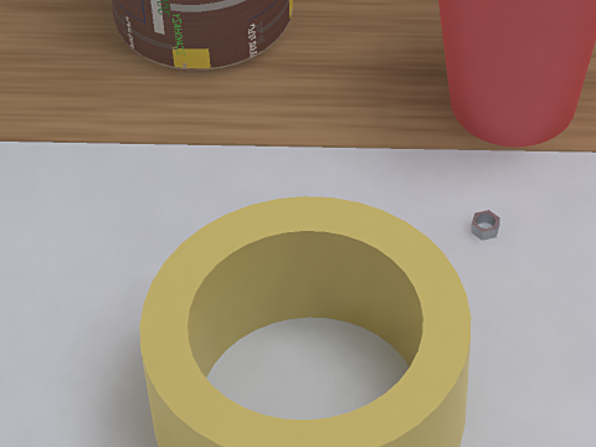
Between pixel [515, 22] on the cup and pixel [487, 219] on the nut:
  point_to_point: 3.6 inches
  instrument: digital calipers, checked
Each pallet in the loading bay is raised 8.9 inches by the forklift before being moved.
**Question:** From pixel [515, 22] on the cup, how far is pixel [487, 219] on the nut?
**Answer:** 3.6 inches

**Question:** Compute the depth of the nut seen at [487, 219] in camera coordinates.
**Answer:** approximately 30.8 inches

